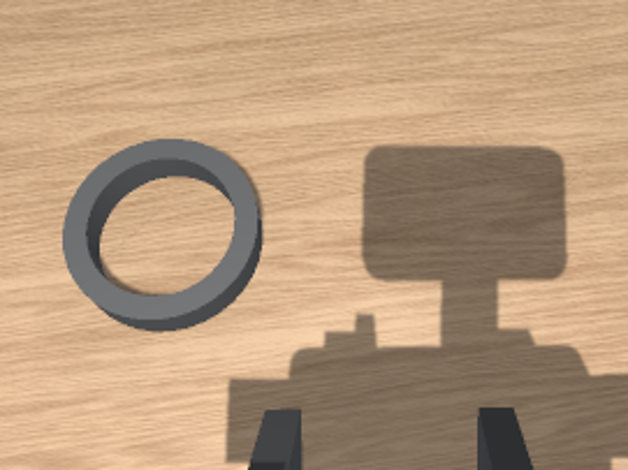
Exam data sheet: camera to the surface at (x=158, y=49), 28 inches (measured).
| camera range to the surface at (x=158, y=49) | 28 inches. |
